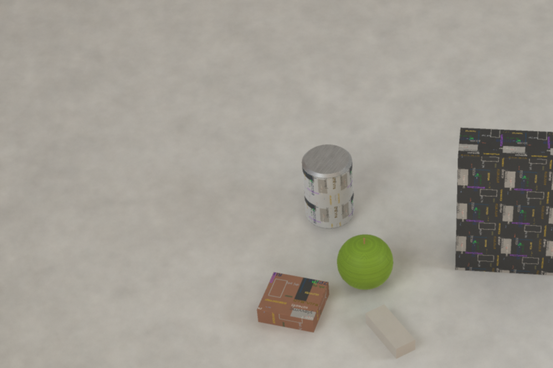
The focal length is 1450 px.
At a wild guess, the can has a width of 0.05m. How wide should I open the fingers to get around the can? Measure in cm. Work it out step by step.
Depth: about 213.4 cm
Edge pixels: (303, 187), (353, 185)
Size in the image = sqrt((353 - 303)^2 + (187 - 185)^2) = 50 px
Real size = depth * size in the image / focal length = 213.4 * 50 / 1450 = 7.4 cm
